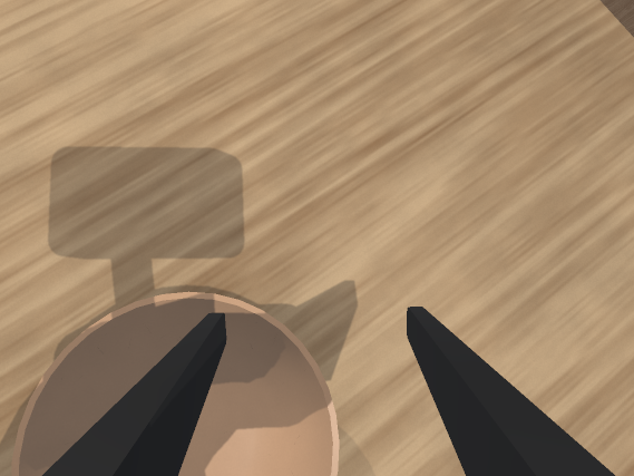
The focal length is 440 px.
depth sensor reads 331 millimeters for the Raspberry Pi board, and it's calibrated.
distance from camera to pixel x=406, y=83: 283 millimeters.
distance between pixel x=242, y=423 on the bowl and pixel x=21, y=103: 221 millimeters.
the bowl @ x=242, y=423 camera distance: 223 millimeters.
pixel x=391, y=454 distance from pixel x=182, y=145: 209 millimeters.
